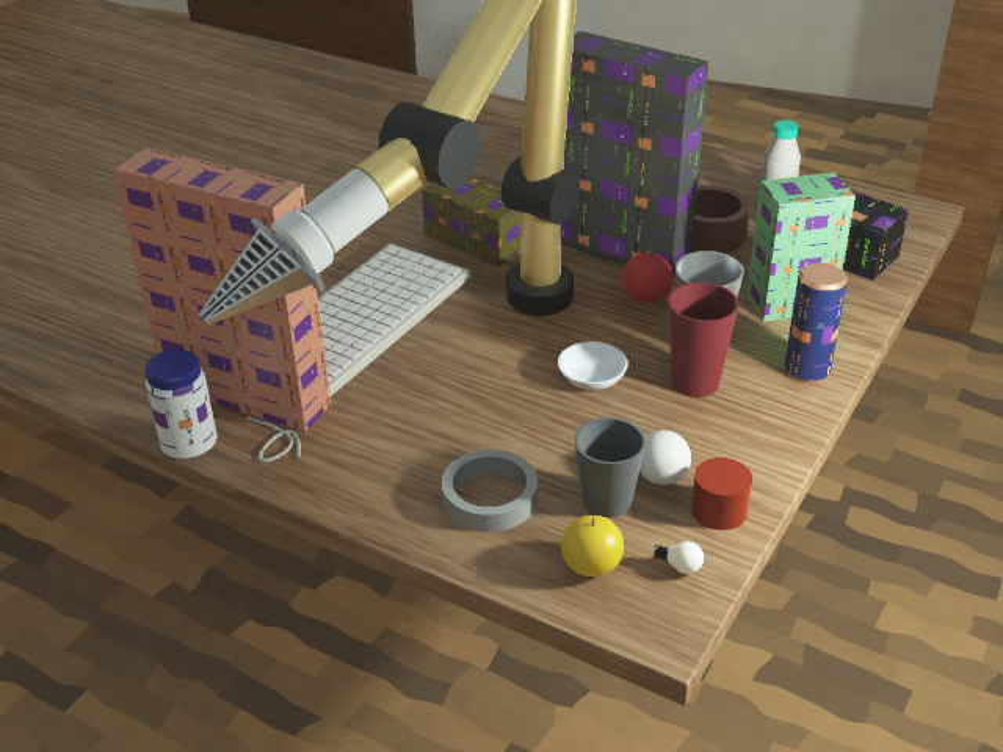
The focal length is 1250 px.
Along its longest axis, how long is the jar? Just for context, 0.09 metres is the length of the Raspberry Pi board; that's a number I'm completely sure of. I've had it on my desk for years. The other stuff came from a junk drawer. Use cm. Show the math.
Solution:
Depth ~ 132.3 cm
Endpoints: (168, 350), (192, 457)
Apparent span = sqrt((192 - 168)**2 + (457 - 350)**2) = 110 px
Physical span = depth * apparent span / focal length = 132.3 * 110 / 1250 = 11.6 cm
